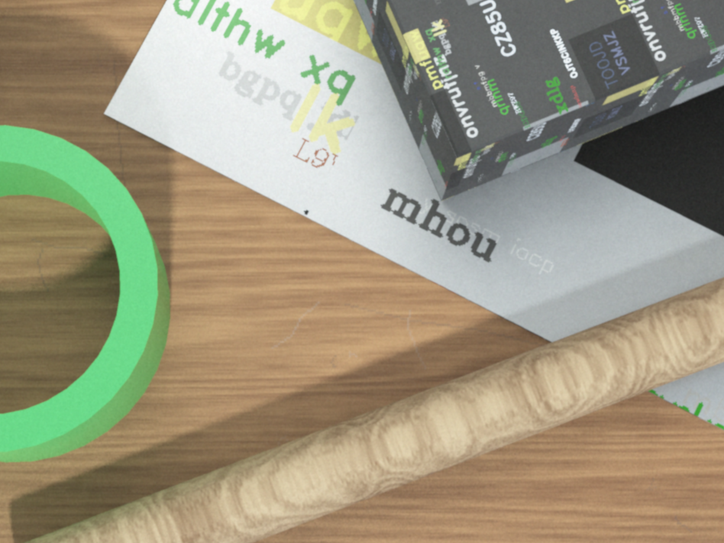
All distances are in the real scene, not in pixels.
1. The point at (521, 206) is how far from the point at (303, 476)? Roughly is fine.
Straight line: 0.12 m.
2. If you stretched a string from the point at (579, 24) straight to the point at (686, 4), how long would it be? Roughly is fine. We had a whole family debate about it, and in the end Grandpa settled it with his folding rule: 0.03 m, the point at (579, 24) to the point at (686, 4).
Straight line: 0.03 m.
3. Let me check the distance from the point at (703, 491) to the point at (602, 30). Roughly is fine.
0.14 m
